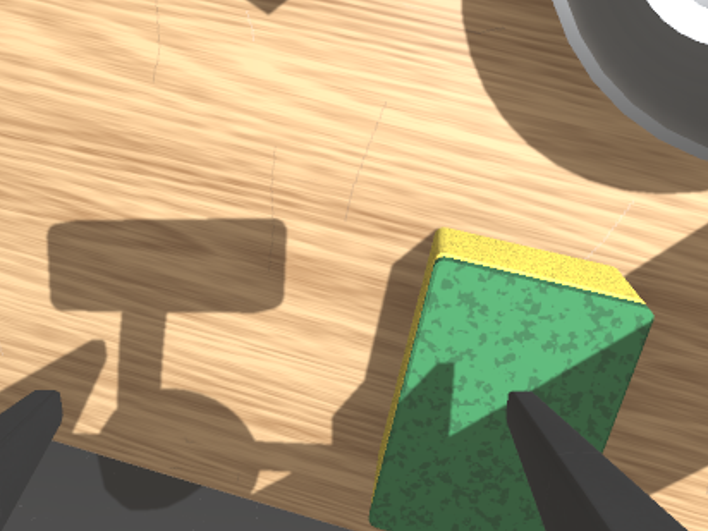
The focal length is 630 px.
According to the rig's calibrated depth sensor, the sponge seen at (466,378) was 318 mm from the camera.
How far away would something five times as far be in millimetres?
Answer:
1590
